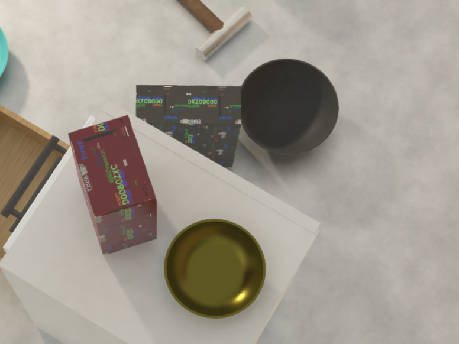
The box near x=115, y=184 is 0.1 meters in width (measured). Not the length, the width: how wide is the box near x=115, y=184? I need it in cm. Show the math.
Real span: about 10.0 cm (your figure)
There's nothing to calculate: the width is 10.0 cm.
